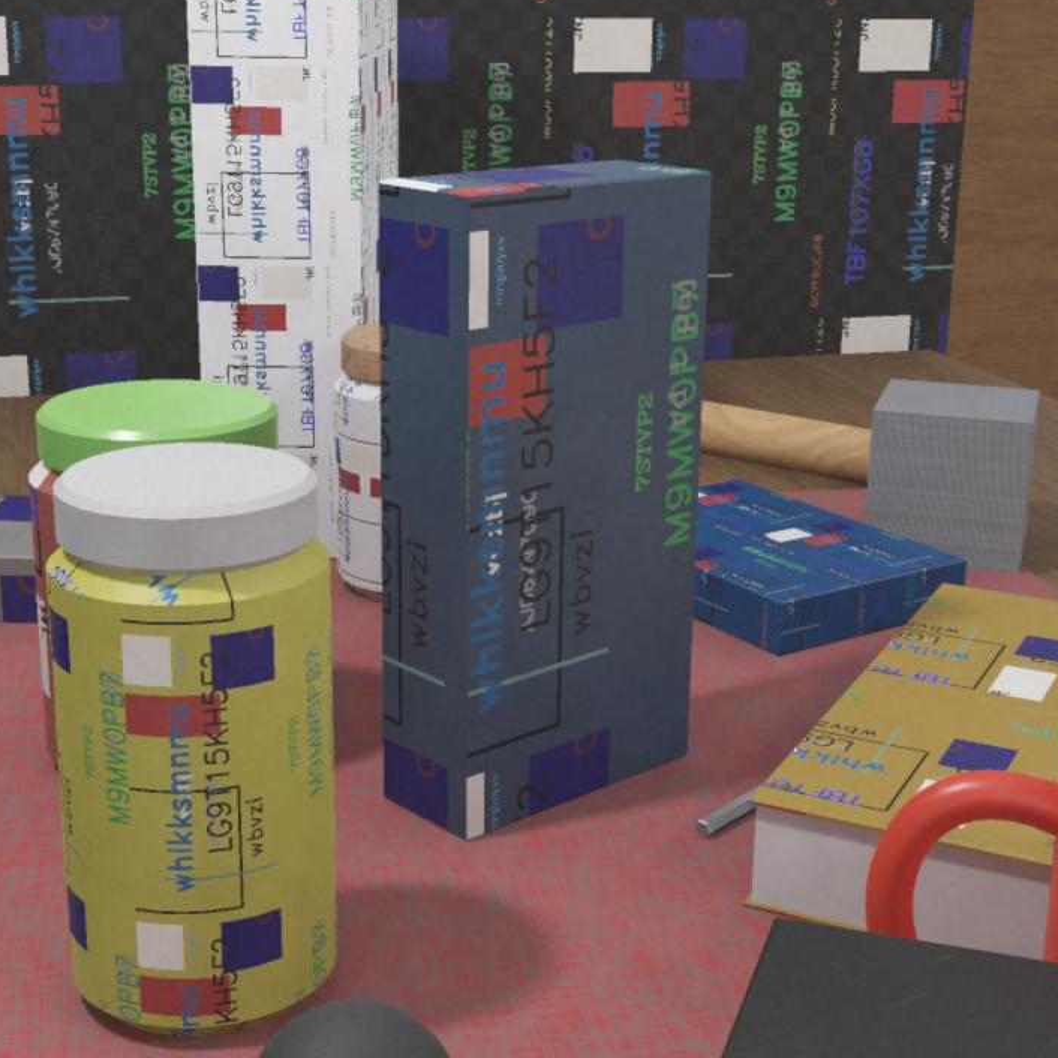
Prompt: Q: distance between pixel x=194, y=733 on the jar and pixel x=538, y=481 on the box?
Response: They're about 5.7 inches apart.

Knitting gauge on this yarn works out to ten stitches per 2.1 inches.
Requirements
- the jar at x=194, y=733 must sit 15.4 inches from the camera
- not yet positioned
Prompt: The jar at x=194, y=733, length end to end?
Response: Probably 5.3 inches.

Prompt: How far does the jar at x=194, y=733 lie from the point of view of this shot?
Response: I'd say 15.6 inches.

